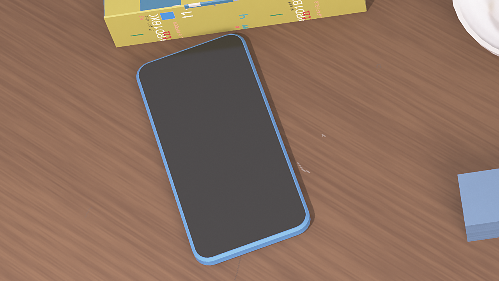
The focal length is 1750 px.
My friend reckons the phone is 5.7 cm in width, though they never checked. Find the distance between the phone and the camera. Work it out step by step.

Physical span ≈ 7.5 cm
Edge pixels: (165, 168), (277, 129)
Span in the image = √((277 − 165)² + (168 − 129)²) = 119 px
Depth = focal length × physical span / span in the image = 1750 × 7.5 / 119 = 110.3 cm
